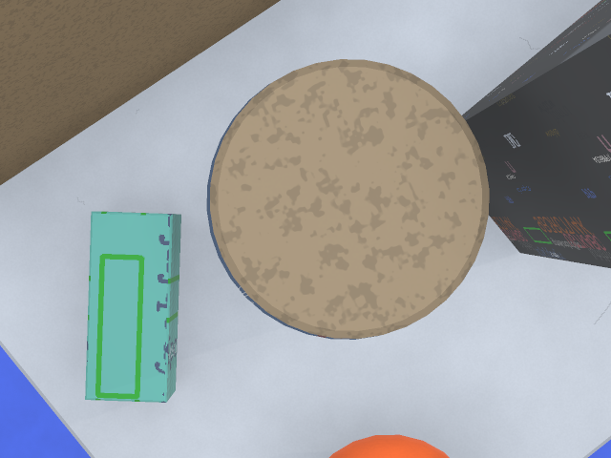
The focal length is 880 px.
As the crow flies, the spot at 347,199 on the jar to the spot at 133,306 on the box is 150 millimetres.
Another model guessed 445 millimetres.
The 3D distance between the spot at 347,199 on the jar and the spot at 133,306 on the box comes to 150 millimetres.
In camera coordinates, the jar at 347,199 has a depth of 195 millimetres.
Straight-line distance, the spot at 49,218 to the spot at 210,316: 74 millimetres.
